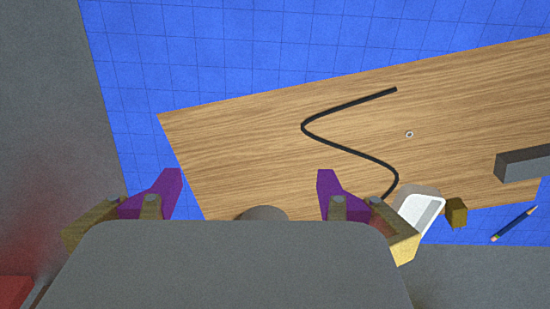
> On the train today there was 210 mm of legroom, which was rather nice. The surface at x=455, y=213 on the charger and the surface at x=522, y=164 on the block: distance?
119 mm
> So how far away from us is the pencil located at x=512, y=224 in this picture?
577 mm
